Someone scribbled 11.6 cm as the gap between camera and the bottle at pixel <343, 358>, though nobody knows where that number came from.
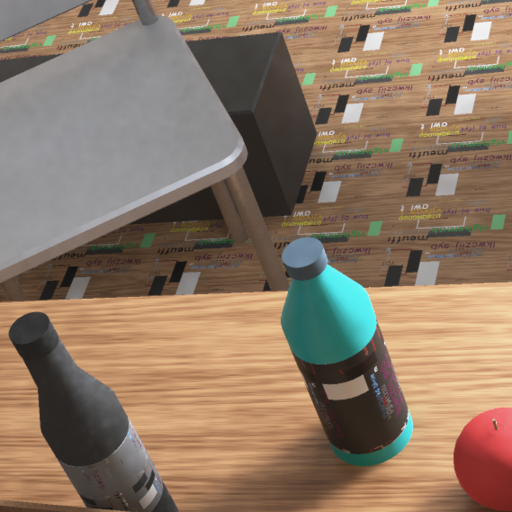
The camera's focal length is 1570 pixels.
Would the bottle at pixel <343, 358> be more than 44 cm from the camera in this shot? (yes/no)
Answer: Yes.
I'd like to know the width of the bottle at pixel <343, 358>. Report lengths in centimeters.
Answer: Approx. 6.5 cm.
